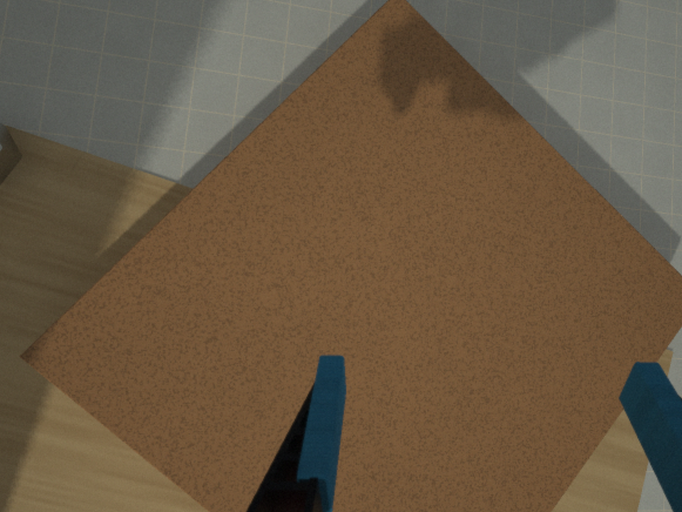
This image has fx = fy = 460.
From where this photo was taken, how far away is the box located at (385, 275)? 23.6 cm
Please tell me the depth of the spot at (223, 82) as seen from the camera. 27.1 cm
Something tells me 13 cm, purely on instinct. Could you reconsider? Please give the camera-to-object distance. 27.1 cm
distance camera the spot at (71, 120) 26.3 cm
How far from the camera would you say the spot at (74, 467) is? 25.2 cm
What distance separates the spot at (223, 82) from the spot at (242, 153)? 6.5 cm
